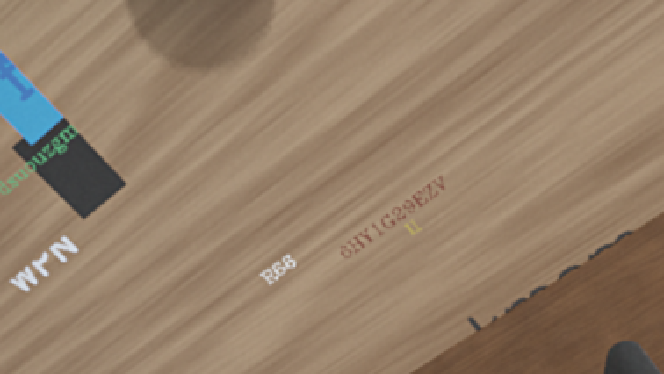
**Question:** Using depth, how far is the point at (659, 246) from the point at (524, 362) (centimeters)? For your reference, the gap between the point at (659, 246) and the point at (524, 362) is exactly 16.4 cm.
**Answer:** It comes to 16.4 cm.

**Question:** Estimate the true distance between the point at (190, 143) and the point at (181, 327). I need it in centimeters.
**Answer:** I get 8.7 cm.

